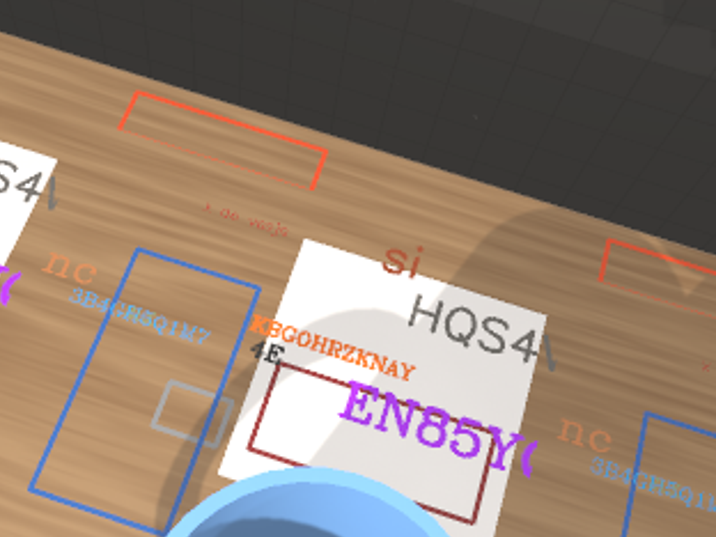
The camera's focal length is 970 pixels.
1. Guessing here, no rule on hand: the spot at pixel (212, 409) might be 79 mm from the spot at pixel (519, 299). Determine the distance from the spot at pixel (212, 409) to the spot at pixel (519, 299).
Roughly 110 mm.
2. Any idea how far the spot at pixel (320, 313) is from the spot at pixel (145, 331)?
Roughly 57 mm.
